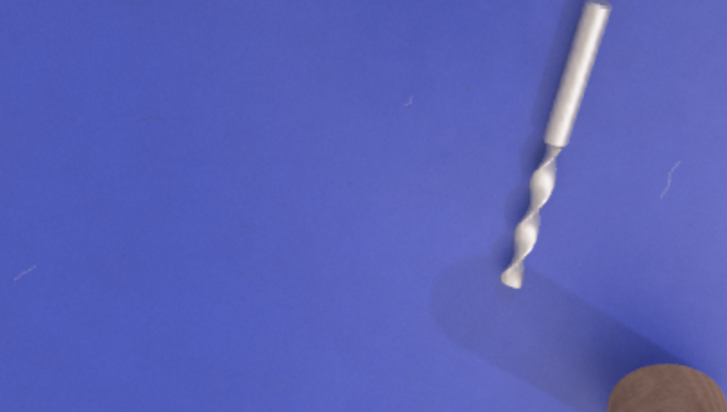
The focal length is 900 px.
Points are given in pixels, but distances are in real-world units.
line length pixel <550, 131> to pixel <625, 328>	5 cm
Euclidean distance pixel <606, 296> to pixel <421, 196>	4 cm
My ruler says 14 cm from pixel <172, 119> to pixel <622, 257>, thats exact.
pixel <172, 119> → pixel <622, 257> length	14 cm
